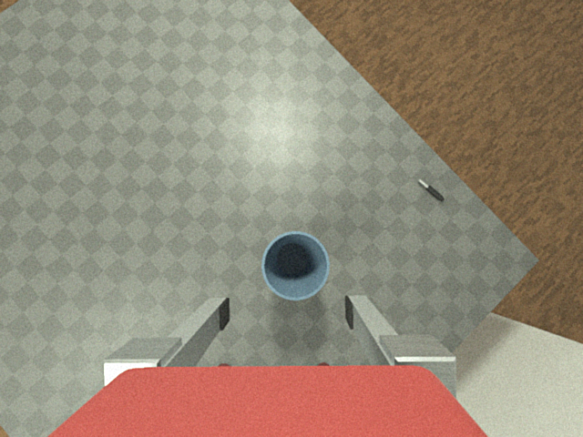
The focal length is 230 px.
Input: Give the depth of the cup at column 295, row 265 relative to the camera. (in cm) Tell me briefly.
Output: About 35.7 cm from the camera.
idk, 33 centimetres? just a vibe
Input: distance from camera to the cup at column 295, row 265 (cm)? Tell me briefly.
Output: The camera is 35.7 cm from the cup at column 295, row 265.
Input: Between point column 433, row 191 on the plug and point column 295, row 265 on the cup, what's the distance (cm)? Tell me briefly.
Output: It comes to 24.9 cm.
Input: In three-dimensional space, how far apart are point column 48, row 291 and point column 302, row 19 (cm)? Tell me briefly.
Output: roughly 59.5 cm
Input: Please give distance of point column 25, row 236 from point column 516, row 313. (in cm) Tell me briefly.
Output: I'd say 159.4 cm.
